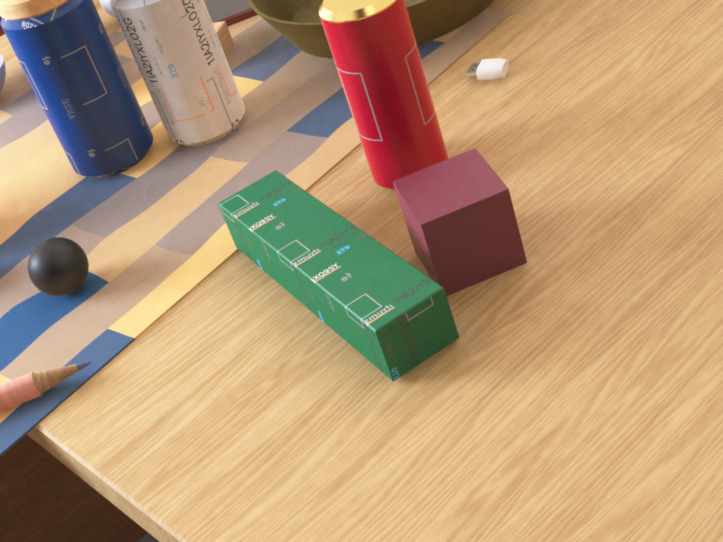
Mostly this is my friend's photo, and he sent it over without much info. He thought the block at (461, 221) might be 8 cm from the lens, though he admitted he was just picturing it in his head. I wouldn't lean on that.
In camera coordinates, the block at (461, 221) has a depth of 68 cm.
